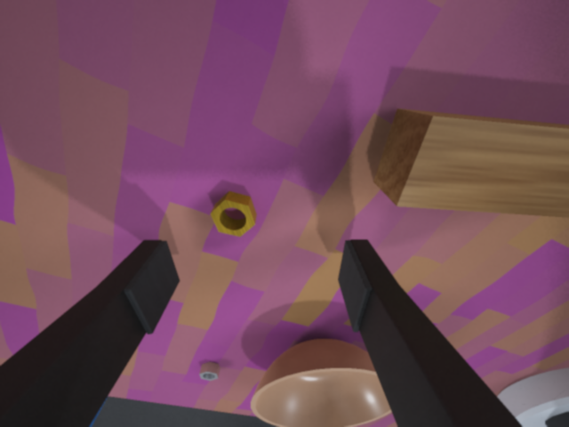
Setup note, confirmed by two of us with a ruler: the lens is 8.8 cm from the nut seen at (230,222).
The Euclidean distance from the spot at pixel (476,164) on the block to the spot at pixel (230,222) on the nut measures 8.3 cm.
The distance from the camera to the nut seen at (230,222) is 8.8 cm.
